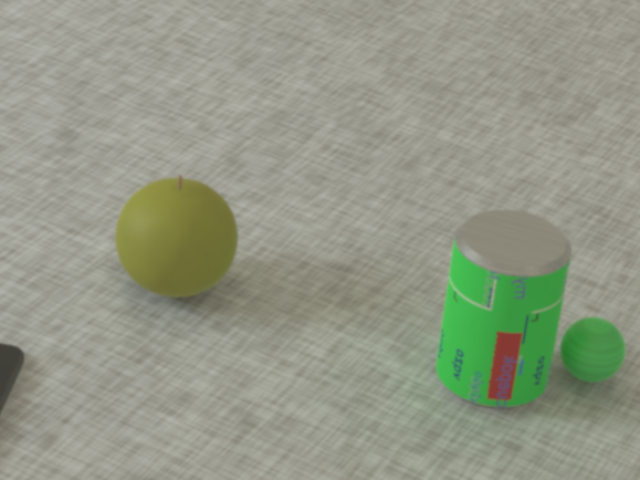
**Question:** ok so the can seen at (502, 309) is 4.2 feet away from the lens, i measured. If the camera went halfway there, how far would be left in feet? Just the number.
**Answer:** 2.1

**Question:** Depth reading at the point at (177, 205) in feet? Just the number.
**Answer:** 4.5

